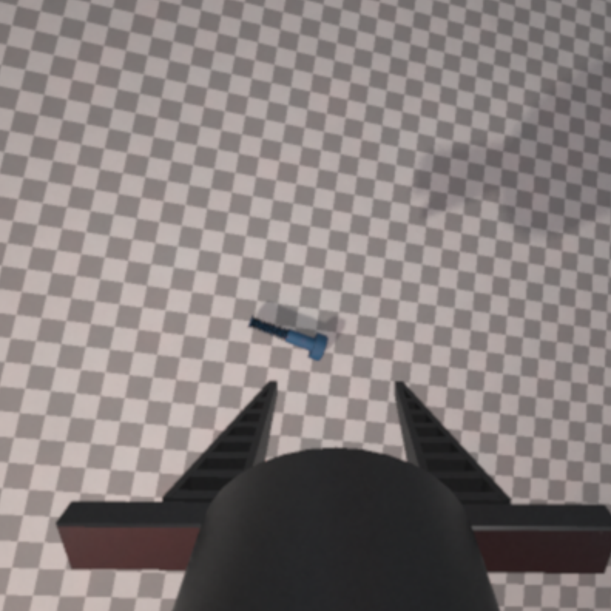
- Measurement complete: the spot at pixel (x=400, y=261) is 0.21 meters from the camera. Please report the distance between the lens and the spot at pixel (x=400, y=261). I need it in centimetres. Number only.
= 21
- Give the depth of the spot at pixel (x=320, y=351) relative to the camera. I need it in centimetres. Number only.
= 19.2
